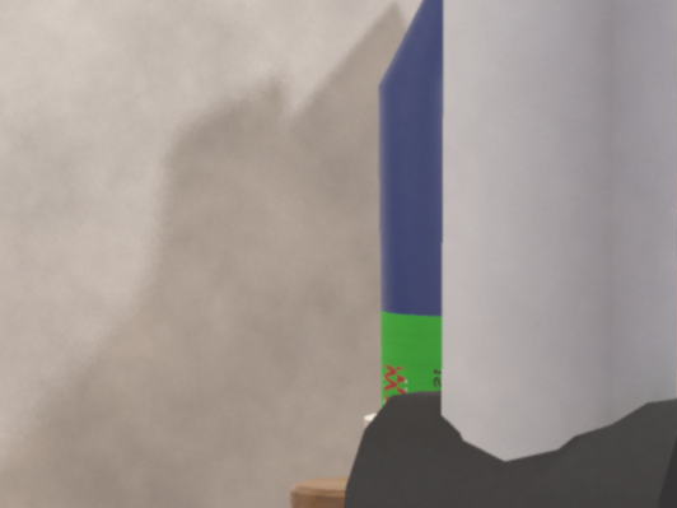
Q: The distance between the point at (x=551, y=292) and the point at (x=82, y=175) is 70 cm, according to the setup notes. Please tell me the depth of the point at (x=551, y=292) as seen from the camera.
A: 120 cm
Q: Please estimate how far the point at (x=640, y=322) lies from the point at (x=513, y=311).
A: 3 cm
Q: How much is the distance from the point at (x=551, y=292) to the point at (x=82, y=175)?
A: 70 cm
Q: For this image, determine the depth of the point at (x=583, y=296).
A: 120 cm
